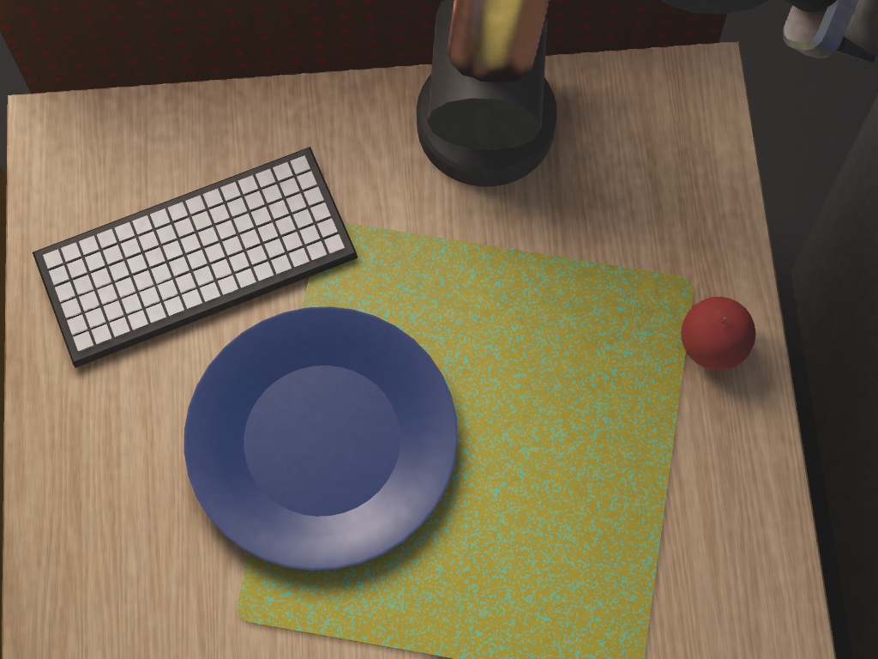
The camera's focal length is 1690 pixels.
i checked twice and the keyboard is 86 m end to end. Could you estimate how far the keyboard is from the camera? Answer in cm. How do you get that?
86 m can't be right, so I'll go by the picture.
Real size ≈ 30.0 cm
Edges: (53, 310), (334, 202)
Size in the image = √((334 - 53)² + (310 - 202)²) = 301 px
Depth = focal length × real size / size in the image = 1690 × 30.0 / 301 = 168.4 cm
